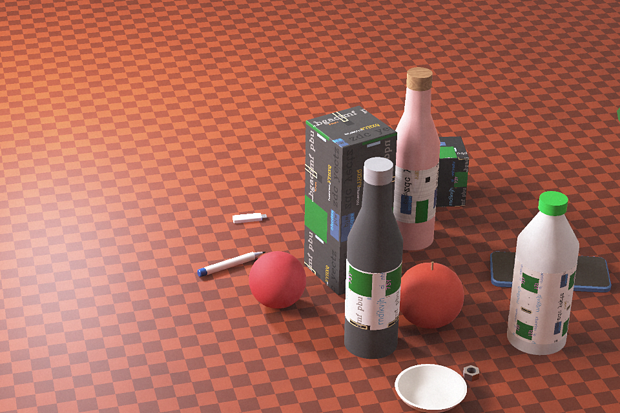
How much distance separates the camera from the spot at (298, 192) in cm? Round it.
177 cm from the camera.
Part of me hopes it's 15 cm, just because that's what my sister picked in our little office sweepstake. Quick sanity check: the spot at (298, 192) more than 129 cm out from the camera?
Yes.
